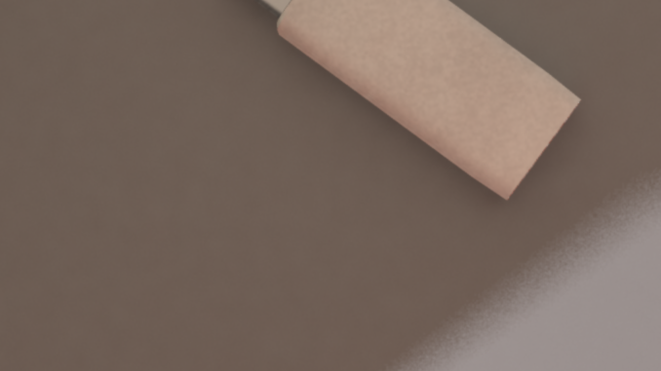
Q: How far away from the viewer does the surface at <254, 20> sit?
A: Approx. 354 mm
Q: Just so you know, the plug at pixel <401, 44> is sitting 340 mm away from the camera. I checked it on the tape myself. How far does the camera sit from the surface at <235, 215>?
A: Approx. 348 mm
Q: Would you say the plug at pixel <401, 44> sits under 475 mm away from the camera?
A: Yes
